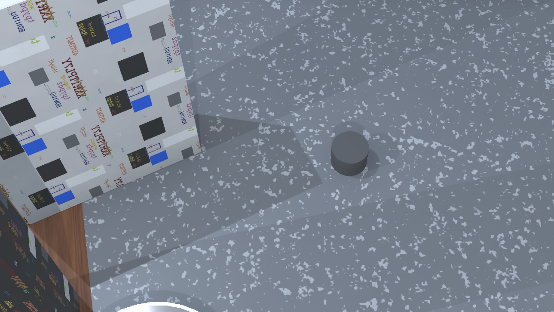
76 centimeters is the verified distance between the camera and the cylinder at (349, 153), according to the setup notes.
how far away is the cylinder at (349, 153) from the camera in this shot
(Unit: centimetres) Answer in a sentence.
The cylinder at (349, 153) has a depth from the camera of 76 centimeters.
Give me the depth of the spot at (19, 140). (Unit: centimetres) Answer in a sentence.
The spot at (19, 140) is at a depth of 64.5 centimeters.
